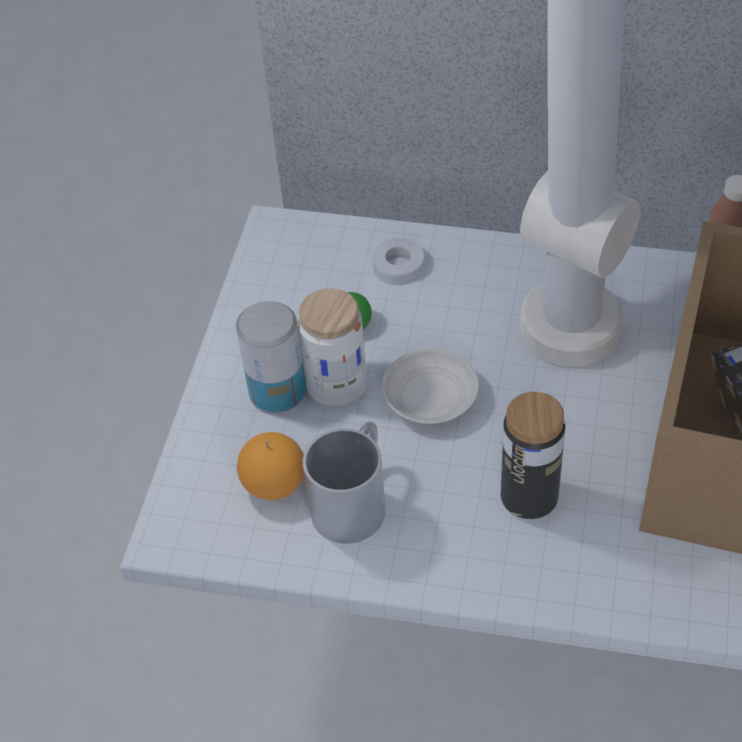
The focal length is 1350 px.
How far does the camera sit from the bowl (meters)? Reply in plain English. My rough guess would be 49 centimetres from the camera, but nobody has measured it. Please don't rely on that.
Its depth is about 1.54 m.
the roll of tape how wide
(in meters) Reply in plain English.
Something like 0.06 m.
